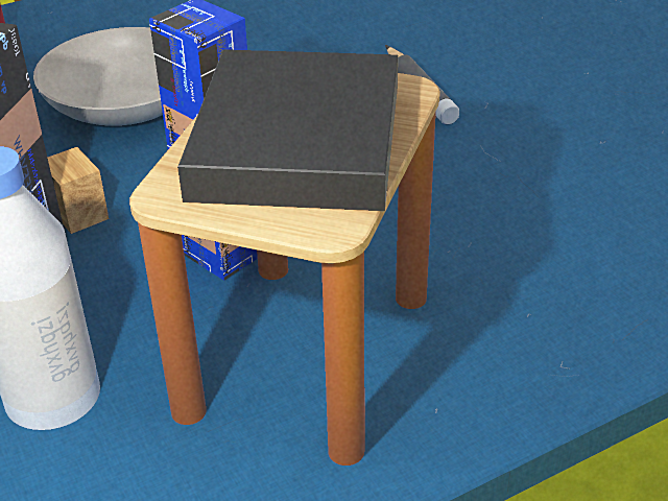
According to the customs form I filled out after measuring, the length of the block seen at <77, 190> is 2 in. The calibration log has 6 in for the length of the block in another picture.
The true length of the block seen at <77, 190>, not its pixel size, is 2 in.
